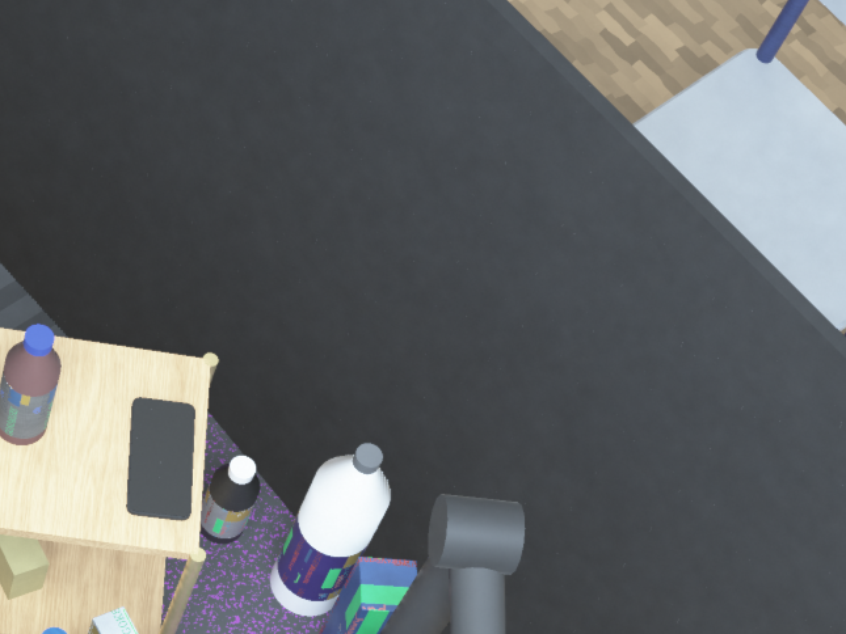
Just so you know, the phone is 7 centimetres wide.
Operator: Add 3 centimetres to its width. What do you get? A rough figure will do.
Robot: Going by the figure you gave, it's 10 centimetres.
